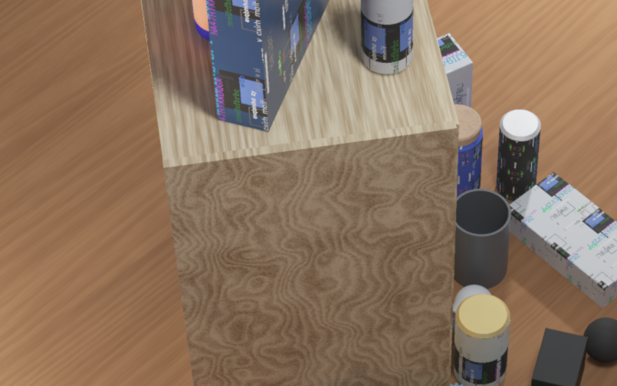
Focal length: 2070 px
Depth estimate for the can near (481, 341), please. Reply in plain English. Depth: 8.1 ft.
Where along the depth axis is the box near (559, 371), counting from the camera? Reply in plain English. It's 8.2 ft away.
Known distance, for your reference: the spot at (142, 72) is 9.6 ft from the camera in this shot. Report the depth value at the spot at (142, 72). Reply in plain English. That's 9.6 ft.
